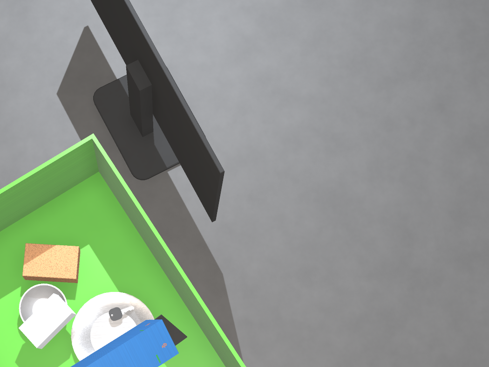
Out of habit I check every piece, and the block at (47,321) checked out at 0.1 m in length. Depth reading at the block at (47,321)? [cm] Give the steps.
Physical size: about 10.0 cm (given)
Edges: (29, 339), (65, 303)
Apparent size = sqrt((65 - 29)^2 + (339 - 303)^2) = 51 px
Focal length: about 1120 px
Depth = focal length * physical size / apparent size = 1120 * 10.0 / 51 = 219.6 cm
